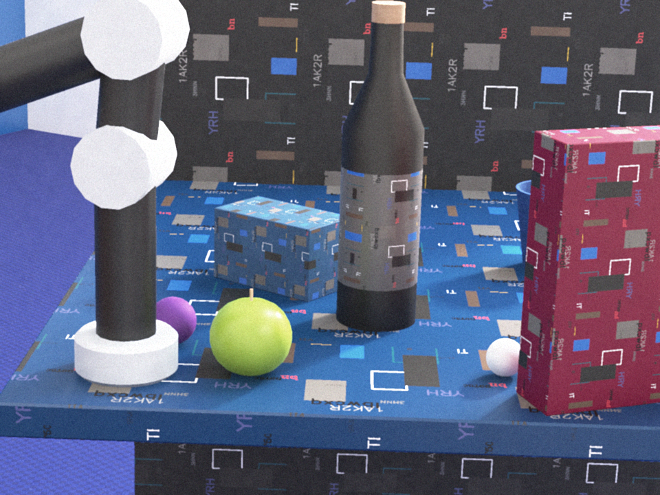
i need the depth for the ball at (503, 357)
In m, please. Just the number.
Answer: 1.226
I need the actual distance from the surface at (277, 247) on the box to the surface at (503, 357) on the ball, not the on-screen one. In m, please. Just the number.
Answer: 0.303
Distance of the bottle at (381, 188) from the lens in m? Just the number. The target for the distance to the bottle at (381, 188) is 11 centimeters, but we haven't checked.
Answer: 1.308
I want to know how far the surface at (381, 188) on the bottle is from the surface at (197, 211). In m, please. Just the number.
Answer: 0.491
